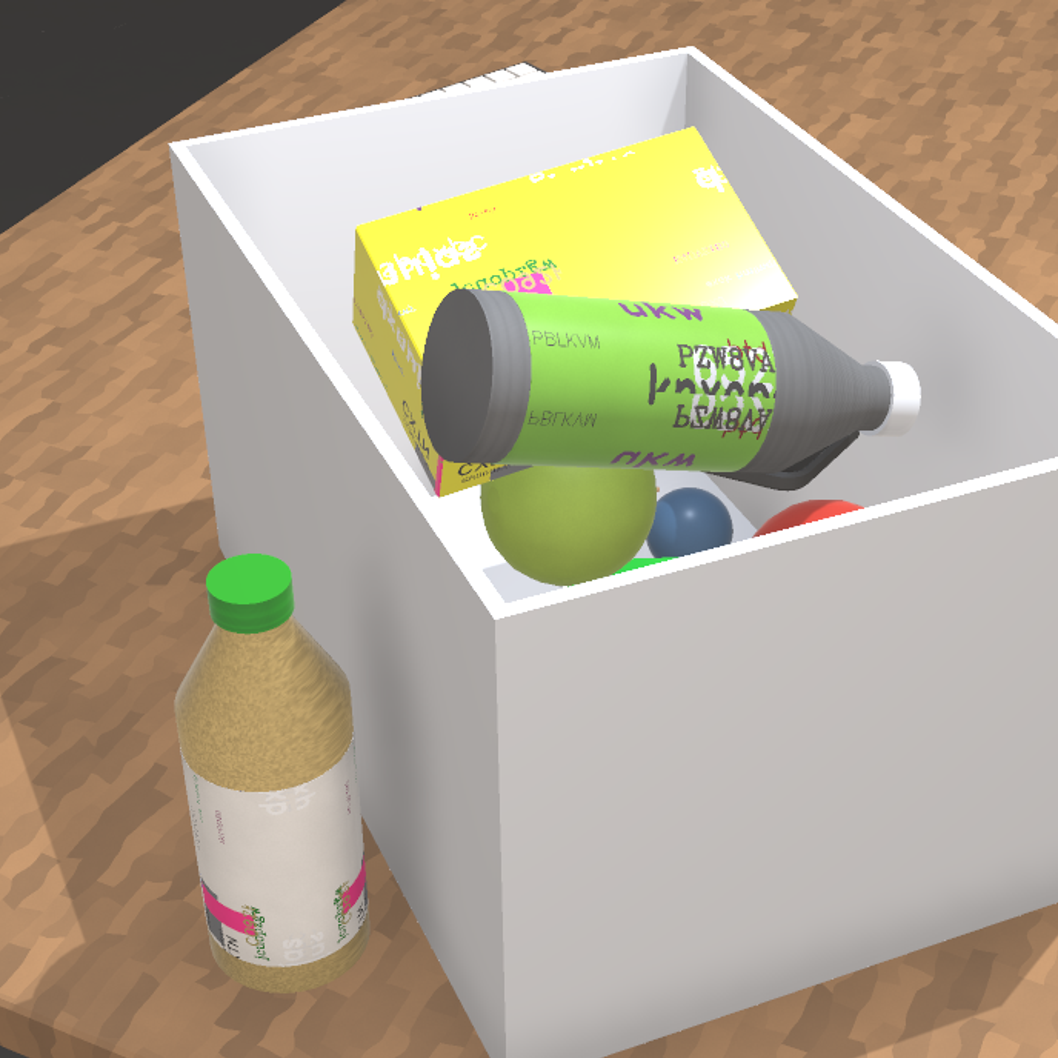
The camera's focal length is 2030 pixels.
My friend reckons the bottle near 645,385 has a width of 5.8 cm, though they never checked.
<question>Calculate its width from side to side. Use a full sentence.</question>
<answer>The true width of the bottle near 645,385 is 6.1 cm.</answer>
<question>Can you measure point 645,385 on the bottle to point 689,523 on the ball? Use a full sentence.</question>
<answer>A straight line from point 645,385 on the bottle to point 689,523 on the ball would be 24.8 cm long.</answer>
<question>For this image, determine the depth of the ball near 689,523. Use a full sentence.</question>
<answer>Seen from the camera, the ball near 689,523 lies at a depth of 97.1 cm.</answer>
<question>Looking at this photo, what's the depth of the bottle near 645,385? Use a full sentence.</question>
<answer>Relative to the camera, the bottle near 645,385 sits at a depth of 73 cm.</answer>
